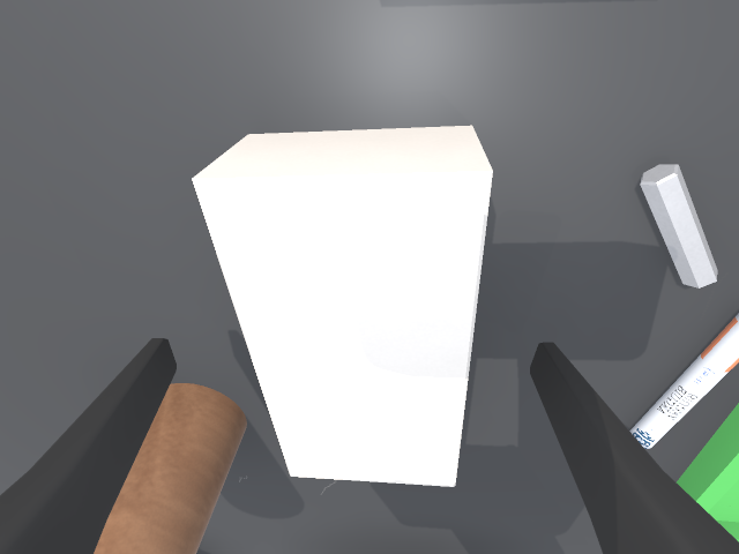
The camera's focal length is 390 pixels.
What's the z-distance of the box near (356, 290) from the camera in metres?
0.083
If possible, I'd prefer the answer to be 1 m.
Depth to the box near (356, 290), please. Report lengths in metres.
0.083
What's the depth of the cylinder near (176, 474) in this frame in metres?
0.132
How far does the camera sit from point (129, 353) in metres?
0.152
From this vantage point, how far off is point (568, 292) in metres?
0.116
